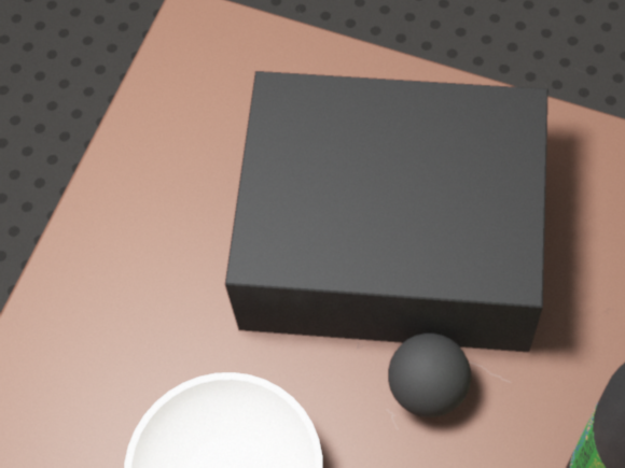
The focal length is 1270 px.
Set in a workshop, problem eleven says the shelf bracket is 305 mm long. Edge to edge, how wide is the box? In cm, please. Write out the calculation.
Distance from the camera ~ 64.1 cm
Edge pixels: (236, 201), (545, 221)
Size in the image = sqrt((545 - 236)**2 + (221 - 201)**2) = 310 px
True size = distance from the camera * size in the image / focal length = 64.1 * 310 / 1270 = 15.6 cm
